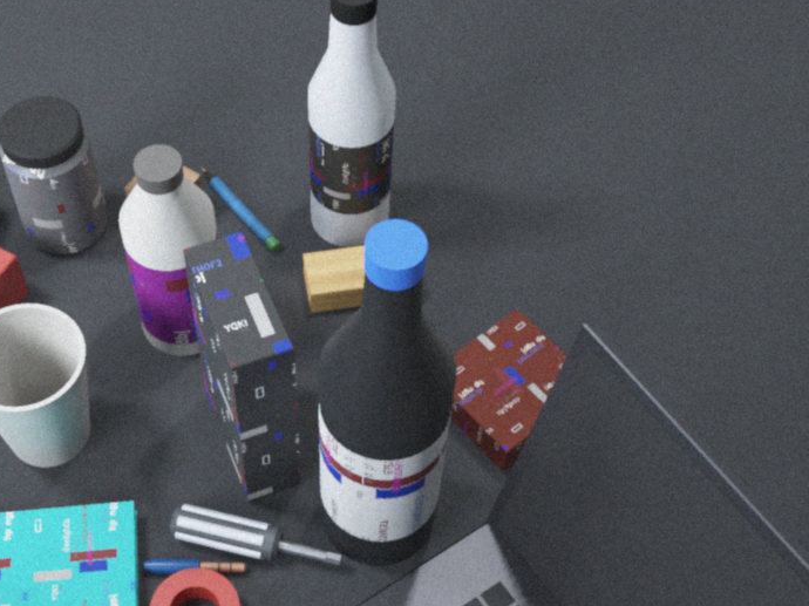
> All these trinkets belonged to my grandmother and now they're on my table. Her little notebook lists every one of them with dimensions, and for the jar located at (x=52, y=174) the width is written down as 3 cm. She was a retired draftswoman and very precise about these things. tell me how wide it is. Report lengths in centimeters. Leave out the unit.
3
